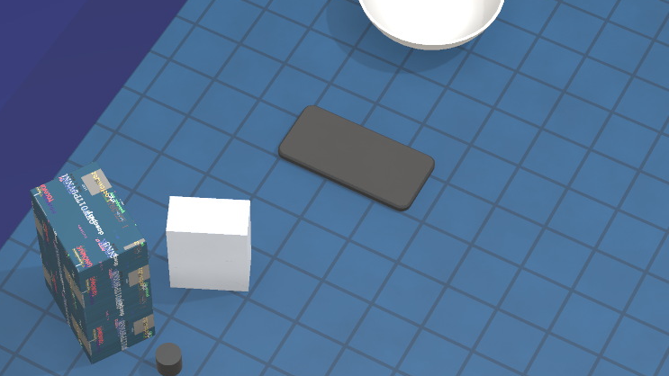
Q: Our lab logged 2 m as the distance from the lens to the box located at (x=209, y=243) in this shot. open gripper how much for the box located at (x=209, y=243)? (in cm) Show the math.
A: Distance from the camera ≈ 200.0 cm (as stated)
Opposite edges: (167, 241), (250, 246)
Span in the image = √((250 − 167)² + (246 − 241)²) = 83 px
Focal length ≈ 2100 px
Actual span = distance from the camera × span in the image ÷ focal length = 200.0 × 83 ÷ 2100 = 7.9 cm
